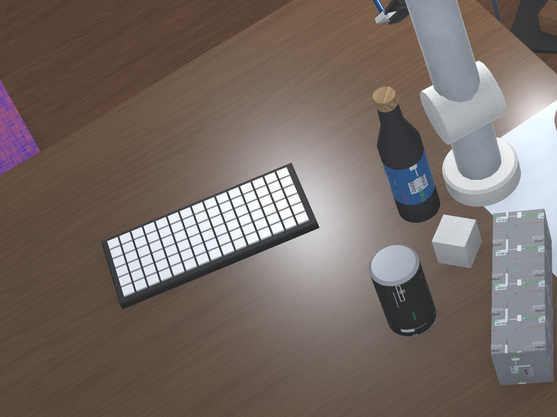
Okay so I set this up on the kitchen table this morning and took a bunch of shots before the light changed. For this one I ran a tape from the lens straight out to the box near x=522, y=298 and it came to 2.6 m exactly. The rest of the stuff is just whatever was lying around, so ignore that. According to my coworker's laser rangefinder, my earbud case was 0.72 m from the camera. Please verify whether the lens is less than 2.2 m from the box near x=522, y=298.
no
